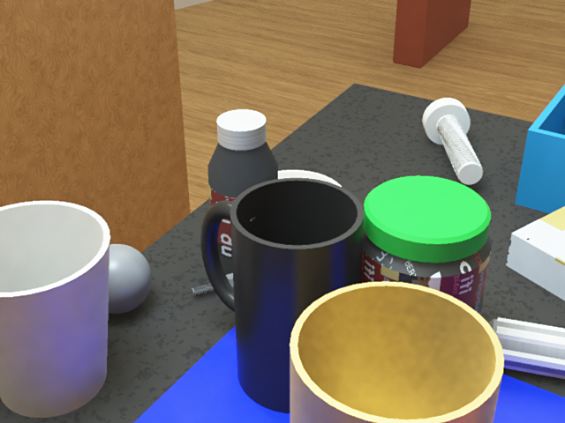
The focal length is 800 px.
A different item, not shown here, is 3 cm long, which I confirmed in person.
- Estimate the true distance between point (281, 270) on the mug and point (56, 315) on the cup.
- Approximately 11 cm.
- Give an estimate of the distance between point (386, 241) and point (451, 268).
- About 3.5 cm, straight-line.
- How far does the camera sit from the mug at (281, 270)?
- Approximately 37.6 cm.
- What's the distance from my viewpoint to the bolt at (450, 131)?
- That's 64.7 cm.
